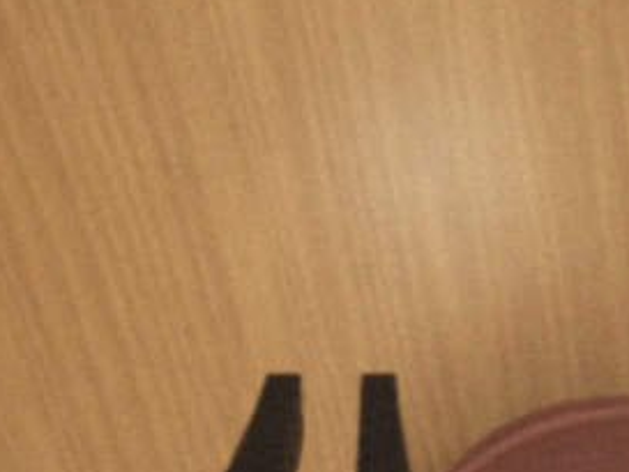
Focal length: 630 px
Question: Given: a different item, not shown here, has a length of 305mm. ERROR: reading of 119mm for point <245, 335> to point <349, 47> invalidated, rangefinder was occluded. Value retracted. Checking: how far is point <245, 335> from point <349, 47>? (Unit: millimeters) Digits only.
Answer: 107

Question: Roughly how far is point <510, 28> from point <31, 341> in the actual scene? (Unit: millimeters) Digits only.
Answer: 202

